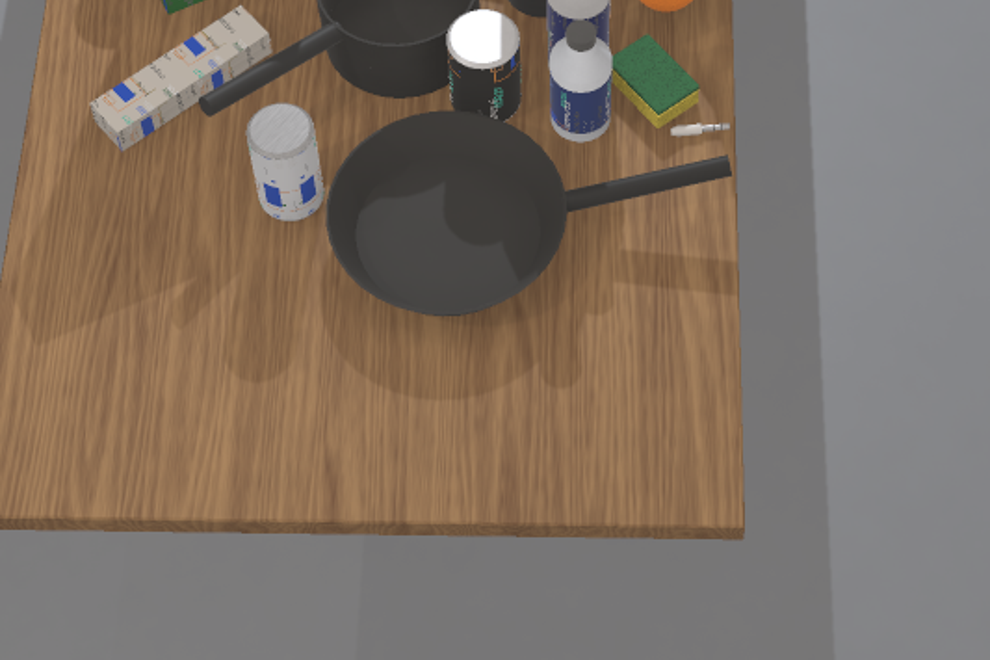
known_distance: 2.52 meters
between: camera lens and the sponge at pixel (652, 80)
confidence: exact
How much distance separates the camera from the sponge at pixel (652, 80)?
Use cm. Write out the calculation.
Distance = 252.0 cm (from the question)
So the depth is 252.0 cm.
